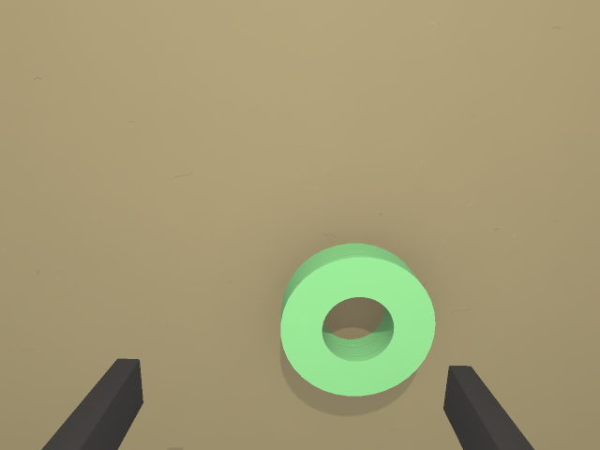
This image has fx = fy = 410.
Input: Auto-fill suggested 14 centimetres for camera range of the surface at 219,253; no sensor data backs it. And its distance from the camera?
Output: about 19.1 centimetres
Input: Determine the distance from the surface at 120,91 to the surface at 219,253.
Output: about 8.1 centimetres
